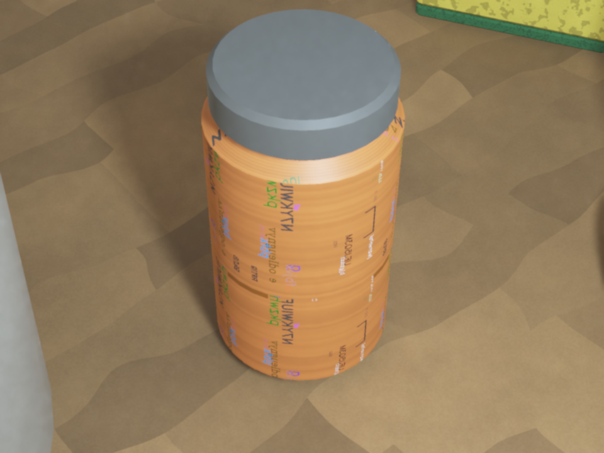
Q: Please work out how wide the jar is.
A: roughly 5.9 cm
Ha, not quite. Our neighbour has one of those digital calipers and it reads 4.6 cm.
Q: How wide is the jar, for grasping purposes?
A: 4.6 cm
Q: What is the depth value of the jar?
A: roughly 23.2 cm
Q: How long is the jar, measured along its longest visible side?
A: roughly 9.8 cm
